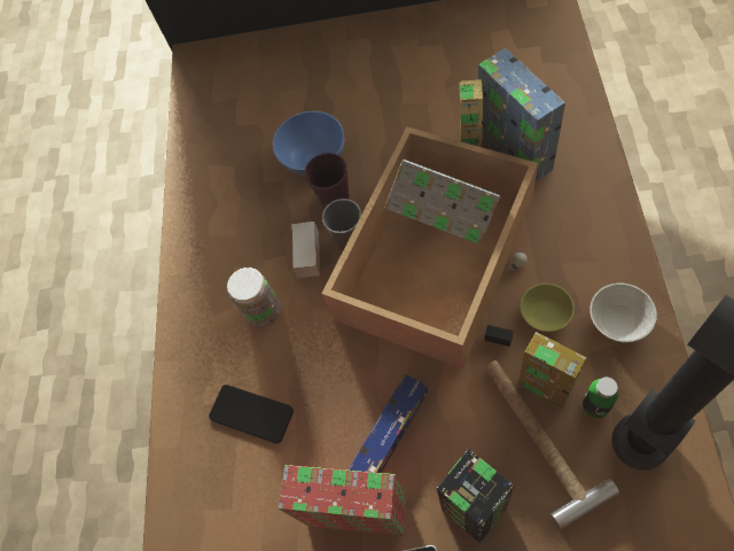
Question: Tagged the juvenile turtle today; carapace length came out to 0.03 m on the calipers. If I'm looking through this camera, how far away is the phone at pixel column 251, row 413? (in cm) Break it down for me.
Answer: Actual size ≈ 6.8 cm
Edges: (244, 432), (257, 395)
Size in the image = √((257 - 244)² + (432 - 395)²) = 39 px
Focal length ≈ 690 px
Depth = focal length × actual size / size in the image = 690 × 6.8 / 39 = 120.3 cm
